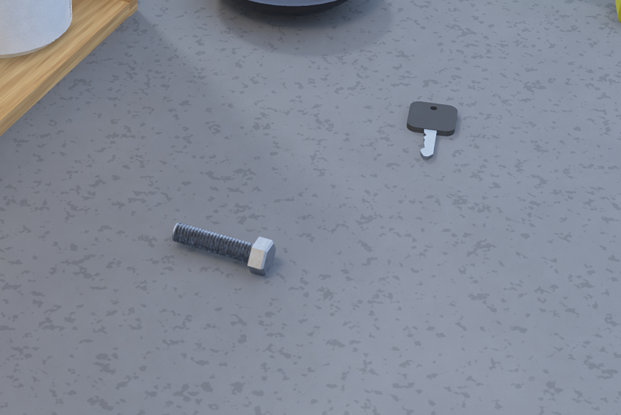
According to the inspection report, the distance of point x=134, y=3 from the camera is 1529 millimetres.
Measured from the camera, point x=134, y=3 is 1529 millimetres away.
